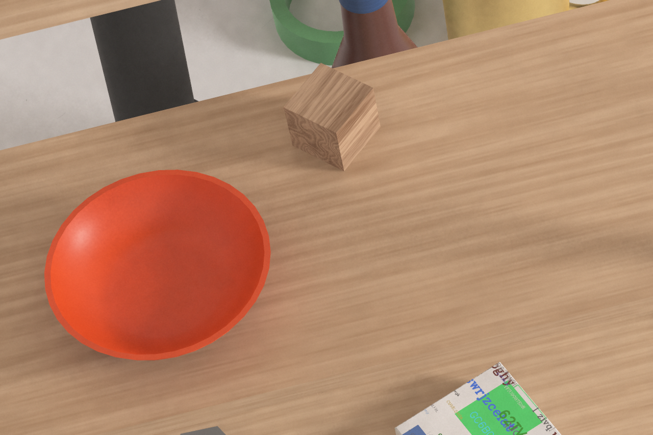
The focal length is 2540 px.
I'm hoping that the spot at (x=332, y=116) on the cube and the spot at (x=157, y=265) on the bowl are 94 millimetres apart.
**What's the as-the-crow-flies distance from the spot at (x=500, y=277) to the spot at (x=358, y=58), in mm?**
approximately 294 millimetres

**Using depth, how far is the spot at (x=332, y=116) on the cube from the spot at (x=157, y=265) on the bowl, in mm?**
approximately 111 millimetres

